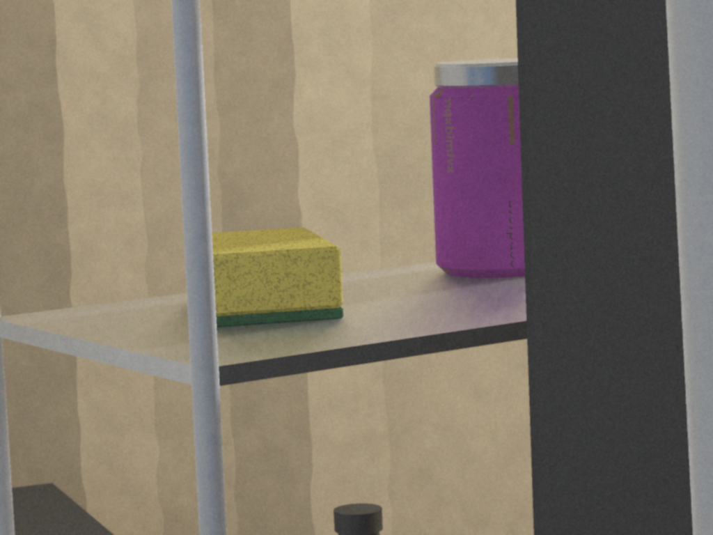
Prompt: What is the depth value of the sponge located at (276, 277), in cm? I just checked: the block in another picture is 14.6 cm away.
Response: 123.4 cm

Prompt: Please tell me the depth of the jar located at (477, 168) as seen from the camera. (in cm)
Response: 137.4 cm

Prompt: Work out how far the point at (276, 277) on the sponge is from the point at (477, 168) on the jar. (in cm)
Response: 19.4 cm

